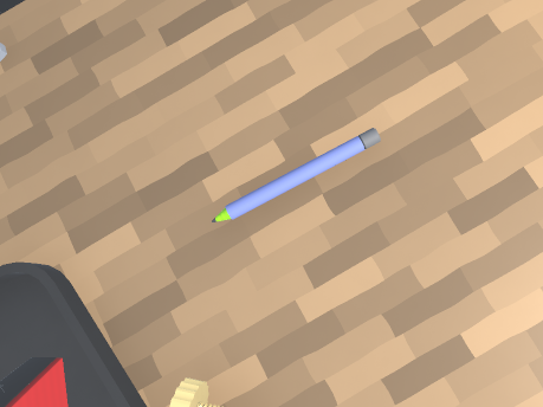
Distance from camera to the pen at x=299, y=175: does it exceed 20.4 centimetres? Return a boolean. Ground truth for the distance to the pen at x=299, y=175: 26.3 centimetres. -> true
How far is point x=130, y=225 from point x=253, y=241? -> 7.4 centimetres
